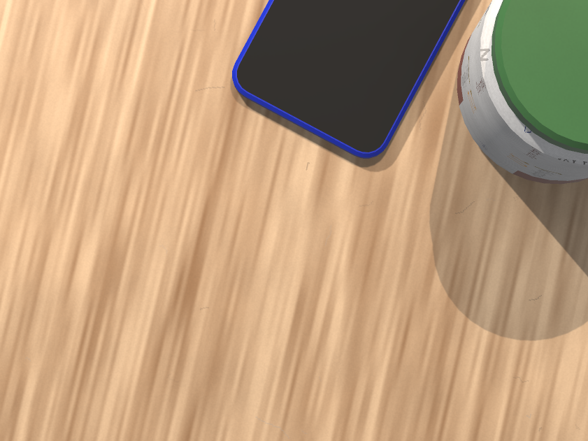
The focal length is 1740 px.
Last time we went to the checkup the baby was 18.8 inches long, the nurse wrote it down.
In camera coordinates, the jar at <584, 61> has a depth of 23.4 inches.
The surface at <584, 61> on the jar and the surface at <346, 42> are 5.4 inches apart.
